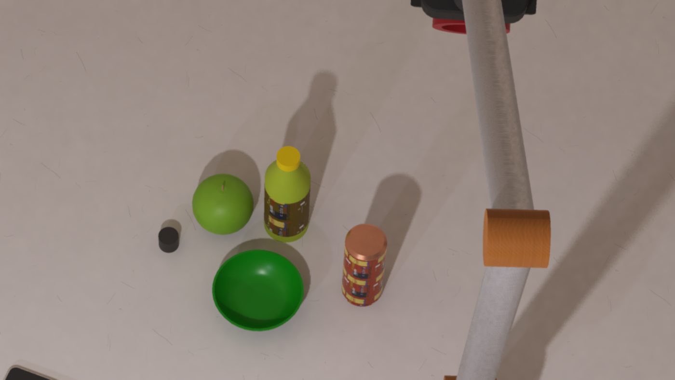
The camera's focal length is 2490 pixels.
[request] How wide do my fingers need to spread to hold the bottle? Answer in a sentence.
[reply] The bottle has a width of 0.2 ft.
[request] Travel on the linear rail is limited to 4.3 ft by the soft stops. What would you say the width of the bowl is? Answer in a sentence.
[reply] The bowl measures 0.4 ft across.
